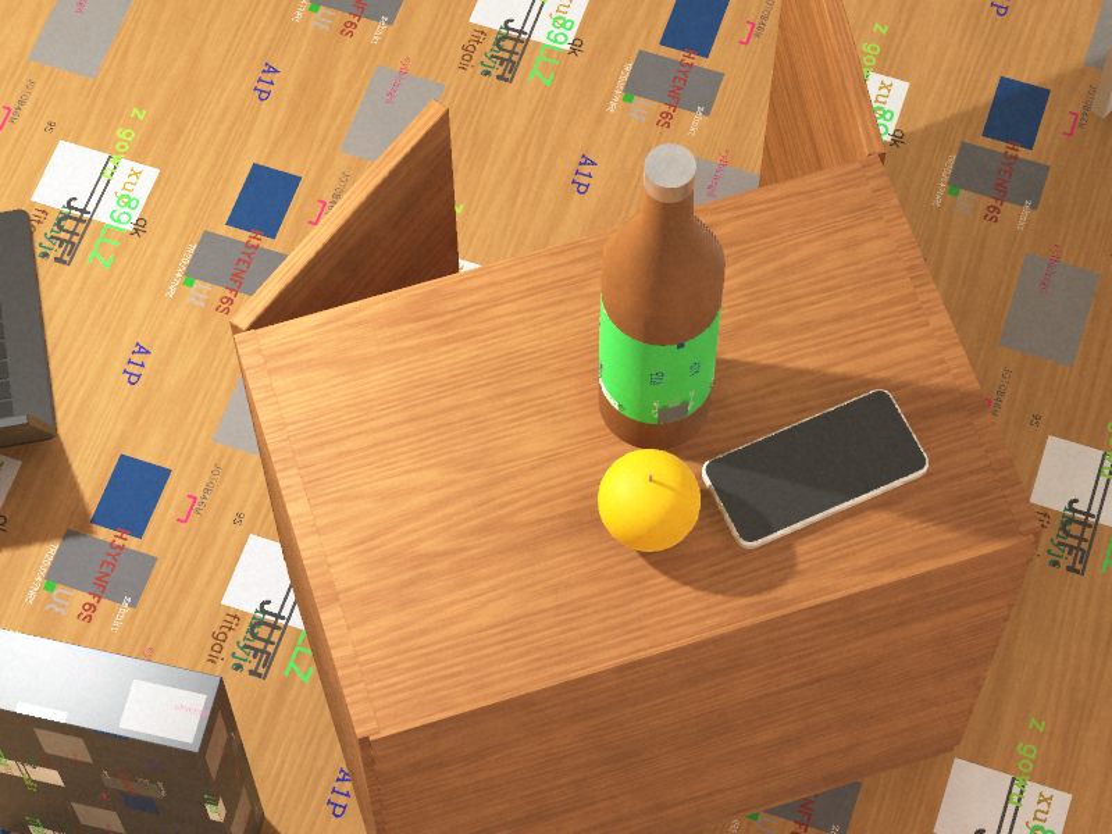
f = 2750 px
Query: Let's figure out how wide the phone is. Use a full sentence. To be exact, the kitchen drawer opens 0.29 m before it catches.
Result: The span of the phone from edge to edge is 0.07 m.
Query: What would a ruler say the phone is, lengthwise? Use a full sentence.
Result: The span of the phone along its longest direction is 0.14 m.
